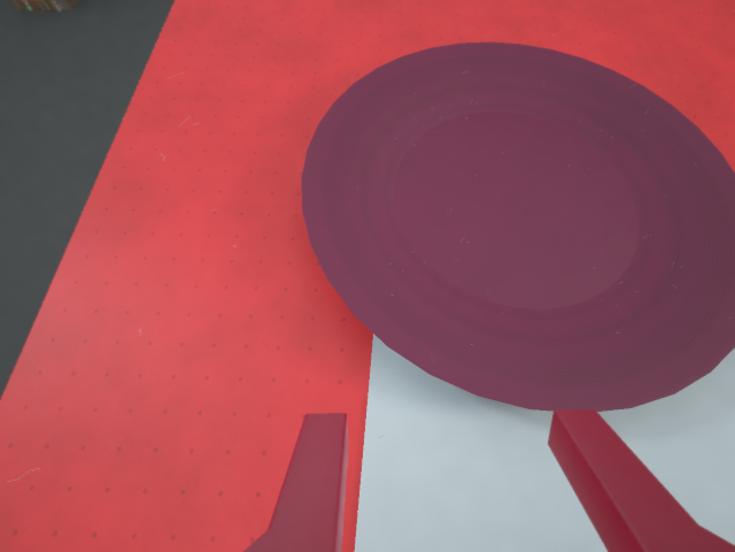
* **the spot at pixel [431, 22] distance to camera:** 33.3 centimeters
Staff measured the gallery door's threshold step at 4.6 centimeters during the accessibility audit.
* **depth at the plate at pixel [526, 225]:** 23.4 centimeters
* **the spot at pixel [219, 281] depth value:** 21.9 centimeters
